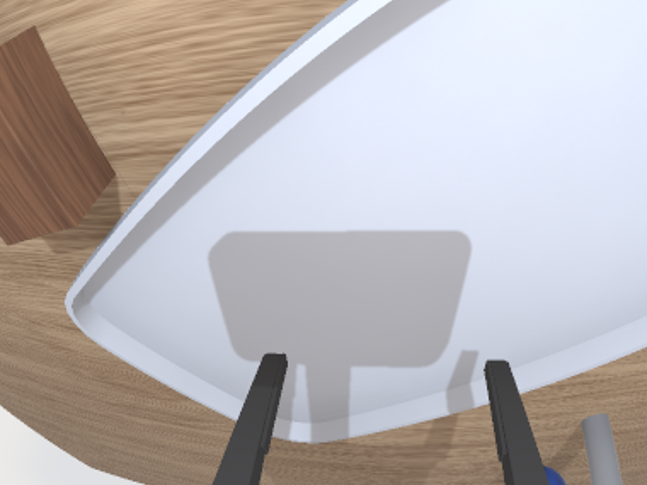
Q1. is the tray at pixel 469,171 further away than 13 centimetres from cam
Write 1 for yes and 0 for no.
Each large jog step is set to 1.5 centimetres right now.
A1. 0

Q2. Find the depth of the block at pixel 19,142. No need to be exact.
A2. 9 centimetres

